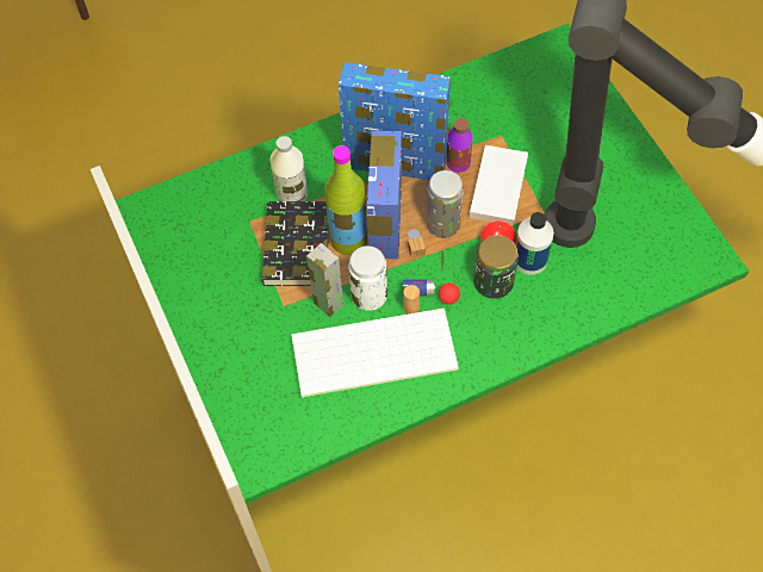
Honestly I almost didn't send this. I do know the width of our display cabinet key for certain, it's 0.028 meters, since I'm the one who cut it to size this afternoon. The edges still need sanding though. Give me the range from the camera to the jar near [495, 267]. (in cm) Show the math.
Physical size ≈ 7.6 cm
Endpoints: (475, 263), (515, 270)
Size in the image = sqrt((515 - 475)^2 + (270 - 263)^2) = 41 px
Focal length ≈ 1160 px
Distance = focal length * physical size / size in the image = 1160 * 7.6 / 41 = 215.0 cm
